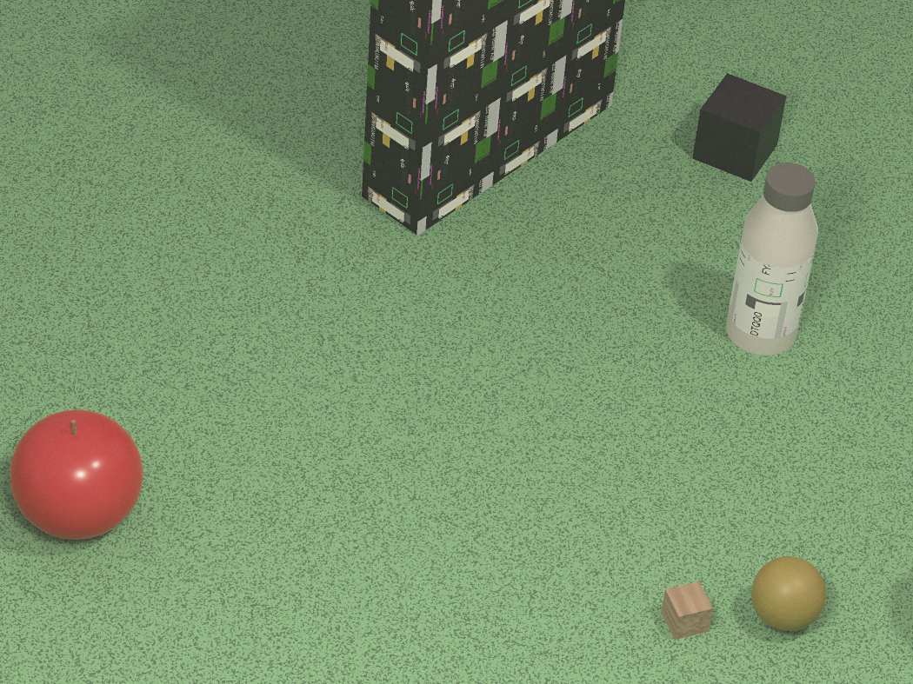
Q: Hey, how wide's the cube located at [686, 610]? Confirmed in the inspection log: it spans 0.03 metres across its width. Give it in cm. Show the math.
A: Physical span = 3.0 cm, as given
There's nothing to calculate: the width is 3.0 cm.
